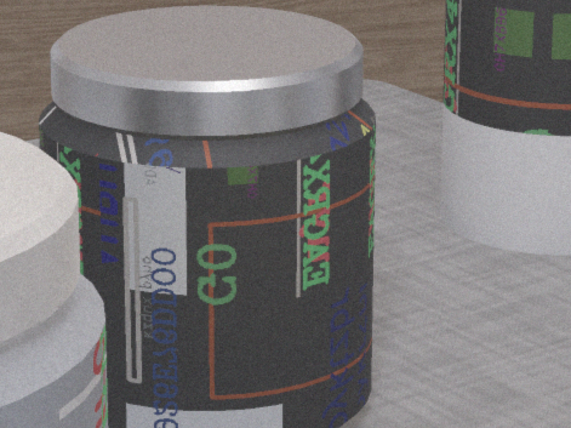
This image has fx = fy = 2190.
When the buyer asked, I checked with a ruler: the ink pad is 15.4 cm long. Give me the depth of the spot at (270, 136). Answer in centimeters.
53.1 cm.
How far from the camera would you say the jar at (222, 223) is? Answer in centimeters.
52.9 cm.
